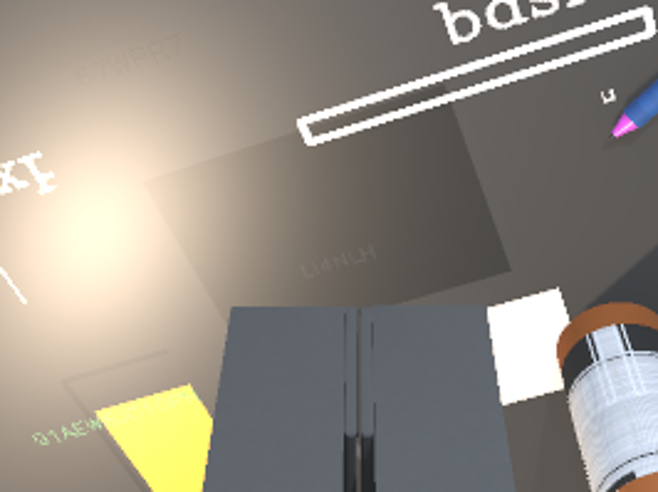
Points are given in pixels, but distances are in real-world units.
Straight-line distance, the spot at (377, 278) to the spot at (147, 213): 0.109 metres.
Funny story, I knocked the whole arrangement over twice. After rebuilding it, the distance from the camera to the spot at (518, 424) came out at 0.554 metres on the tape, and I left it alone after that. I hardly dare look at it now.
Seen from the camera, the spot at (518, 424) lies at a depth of 0.554 metres.
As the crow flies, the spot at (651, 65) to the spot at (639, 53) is 0.009 metres.
